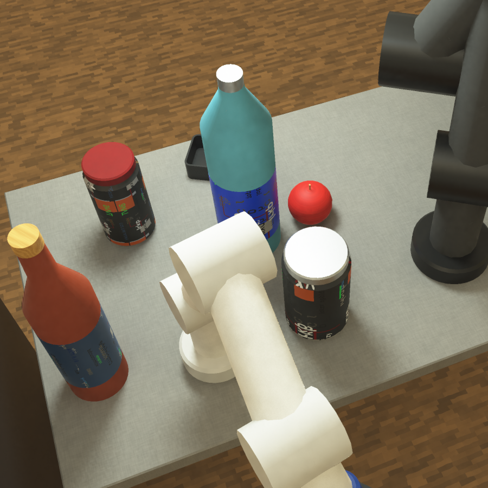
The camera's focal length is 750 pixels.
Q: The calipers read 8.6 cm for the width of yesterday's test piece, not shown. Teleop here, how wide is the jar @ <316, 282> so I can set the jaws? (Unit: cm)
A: In reality, the jar @ <316, 282> is 8.1 centimetres wide.
